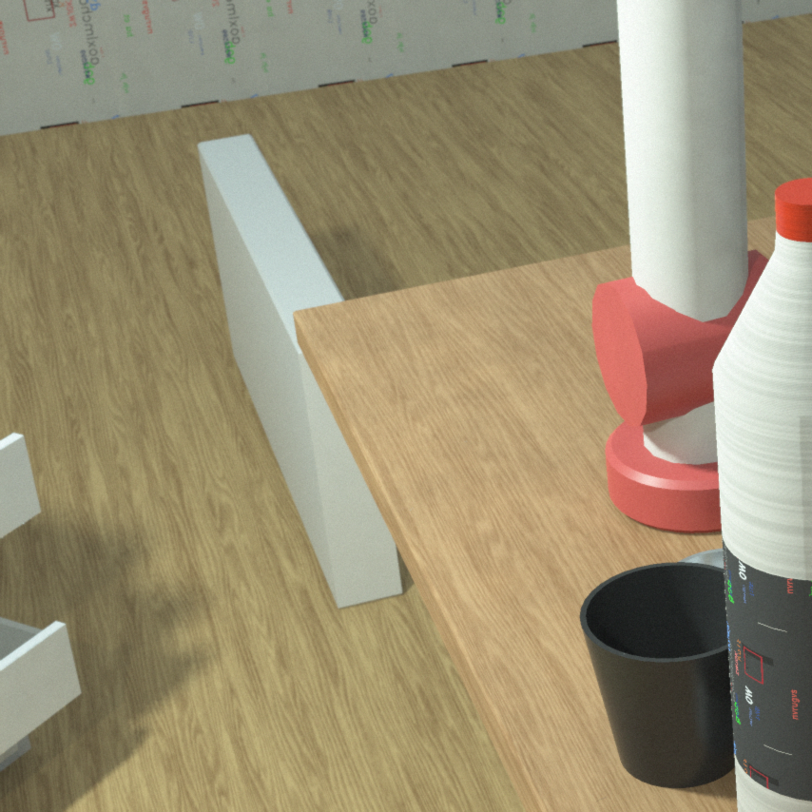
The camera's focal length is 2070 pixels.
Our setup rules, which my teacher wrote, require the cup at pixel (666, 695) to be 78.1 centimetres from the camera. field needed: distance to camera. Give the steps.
Actual span ≈ 6.3 cm
Edge pixels: (597, 679), (728, 672)
Span in the image = √((728 - 597)² + (679 - 672)²) = 131 px
Depth = focal length · actual span / span in the image = 2070 · 6.3 / 131 = 99.5 cm
